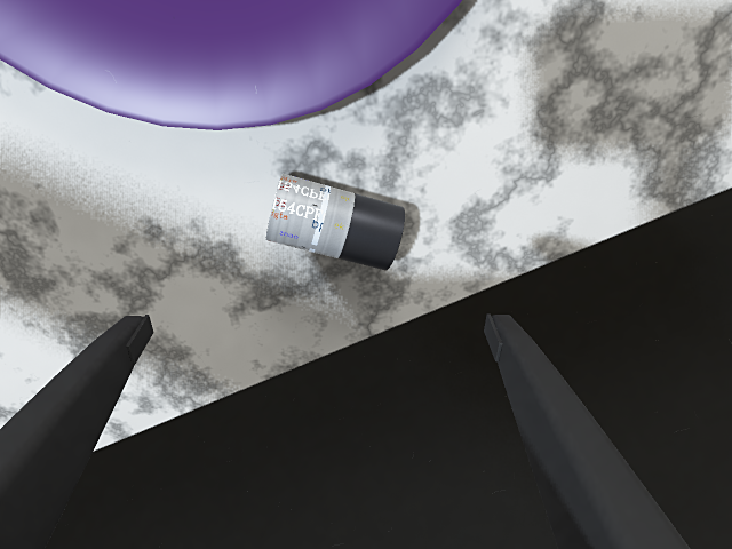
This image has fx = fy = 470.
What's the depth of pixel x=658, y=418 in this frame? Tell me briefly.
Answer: Along the camera's viewing axis, pixel x=658, y=418 is 426mm out.
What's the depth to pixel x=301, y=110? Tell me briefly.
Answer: Pixel x=301, y=110 has a depth from the camera of 202mm.
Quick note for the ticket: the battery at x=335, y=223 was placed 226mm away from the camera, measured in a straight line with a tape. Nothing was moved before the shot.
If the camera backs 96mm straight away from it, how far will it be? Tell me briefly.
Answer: That would be 322mm.
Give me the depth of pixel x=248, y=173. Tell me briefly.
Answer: The depth of pixel x=248, y=173 is 247mm.
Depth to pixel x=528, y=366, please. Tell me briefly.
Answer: In camera coordinates, pixel x=528, y=366 has a depth of 118mm.
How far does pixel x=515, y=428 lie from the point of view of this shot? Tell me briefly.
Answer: Measured from the camera, pixel x=515, y=428 is 509mm away.
